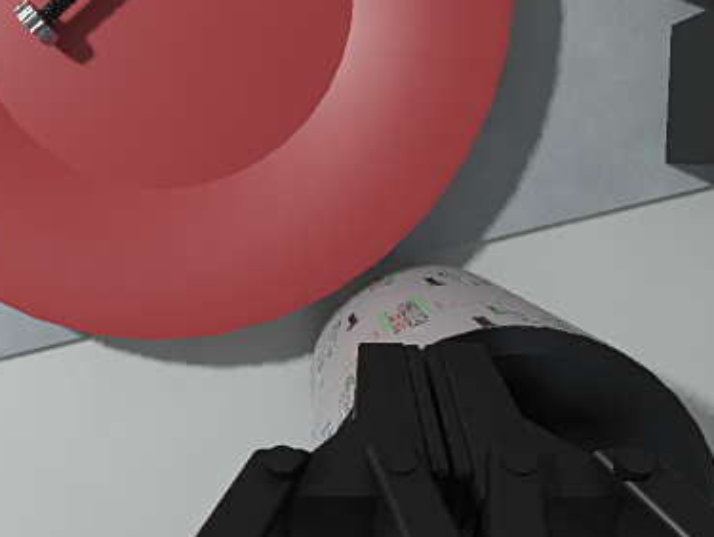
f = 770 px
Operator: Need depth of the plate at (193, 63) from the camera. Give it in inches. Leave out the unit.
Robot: 9
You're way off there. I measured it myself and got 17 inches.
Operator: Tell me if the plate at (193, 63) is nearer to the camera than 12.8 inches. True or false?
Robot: false
